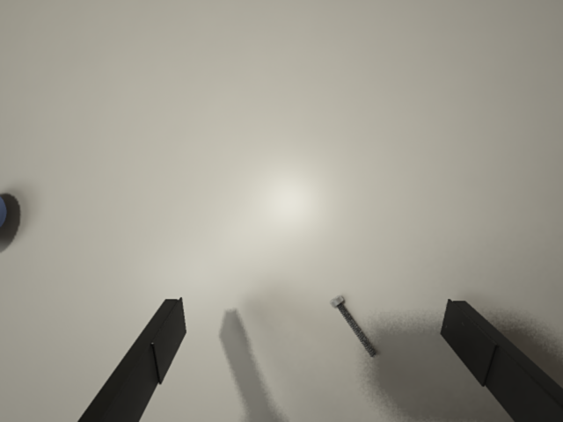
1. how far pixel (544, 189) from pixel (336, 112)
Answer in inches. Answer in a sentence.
It's about 3 in.
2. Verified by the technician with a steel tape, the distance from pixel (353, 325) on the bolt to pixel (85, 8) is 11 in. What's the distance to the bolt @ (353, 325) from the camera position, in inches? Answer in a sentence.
The depth is 4 in.
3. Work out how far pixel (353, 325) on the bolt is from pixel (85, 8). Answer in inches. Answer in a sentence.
I get 11 in.
